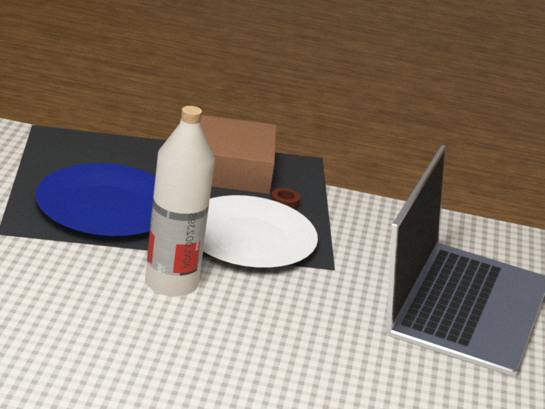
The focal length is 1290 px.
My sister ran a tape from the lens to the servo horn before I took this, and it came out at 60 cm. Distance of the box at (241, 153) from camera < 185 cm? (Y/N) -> N
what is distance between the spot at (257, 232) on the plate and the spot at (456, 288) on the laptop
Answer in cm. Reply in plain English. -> Straight-line distance, the spot at (257, 232) on the plate to the spot at (456, 288) on the laptop: 36 cm.
